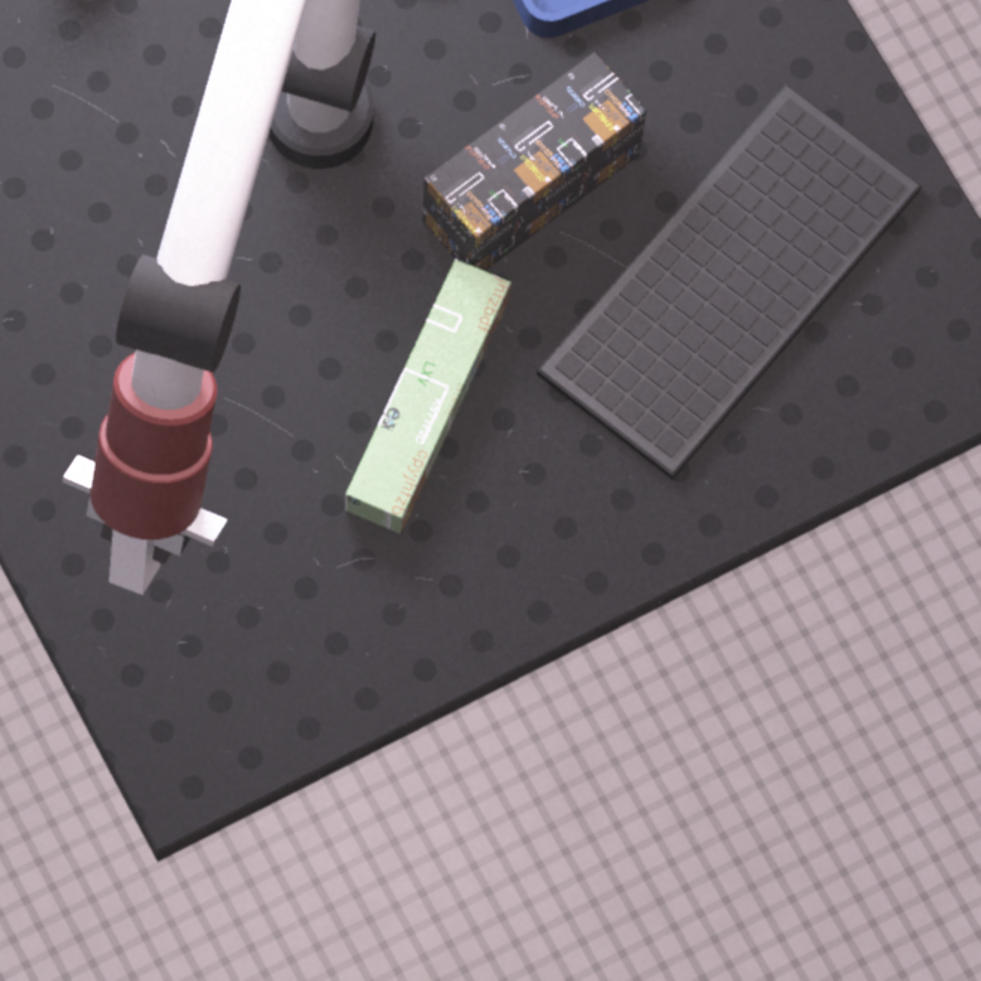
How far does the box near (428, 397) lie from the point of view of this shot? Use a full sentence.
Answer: Measured from the camera, the box near (428, 397) is 3.9 m away.
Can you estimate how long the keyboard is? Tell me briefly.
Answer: Along its longest axis, the keyboard measures 0.3 m.
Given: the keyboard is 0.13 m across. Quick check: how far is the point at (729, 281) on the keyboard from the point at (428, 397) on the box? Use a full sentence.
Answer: A straight line from the point at (729, 281) on the keyboard to the point at (428, 397) on the box would be 0.25 m long.
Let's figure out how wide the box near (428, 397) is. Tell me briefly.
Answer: In reality, the box near (428, 397) is 0.05 m wide.
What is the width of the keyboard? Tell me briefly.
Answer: The keyboard measures 0.13 m across.
